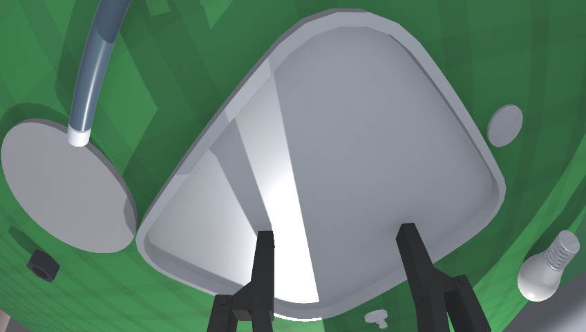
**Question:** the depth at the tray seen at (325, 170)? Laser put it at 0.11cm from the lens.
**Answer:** It looks closer to 11.8cm, so I'd double-check that 0.11cm.

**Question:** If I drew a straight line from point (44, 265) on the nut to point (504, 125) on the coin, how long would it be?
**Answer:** 31.1cm

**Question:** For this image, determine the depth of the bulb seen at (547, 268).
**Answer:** 16.5cm

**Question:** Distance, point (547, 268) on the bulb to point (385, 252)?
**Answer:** 16.8cm

